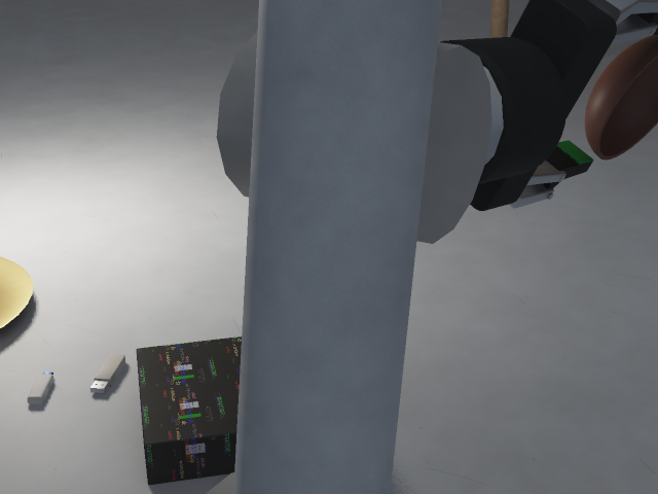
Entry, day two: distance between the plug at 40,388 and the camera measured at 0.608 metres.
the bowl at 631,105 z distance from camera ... 0.511 metres
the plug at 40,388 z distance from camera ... 0.608 metres
